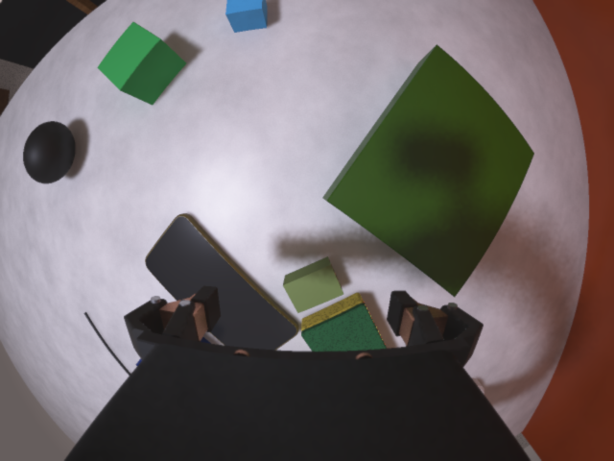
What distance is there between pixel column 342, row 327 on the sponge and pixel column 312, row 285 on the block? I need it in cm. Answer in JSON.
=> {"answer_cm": 4.3}
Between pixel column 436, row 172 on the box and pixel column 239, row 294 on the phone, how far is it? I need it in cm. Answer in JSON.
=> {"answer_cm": 17.8}
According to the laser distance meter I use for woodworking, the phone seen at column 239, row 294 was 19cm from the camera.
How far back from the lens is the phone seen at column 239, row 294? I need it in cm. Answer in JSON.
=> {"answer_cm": 19}
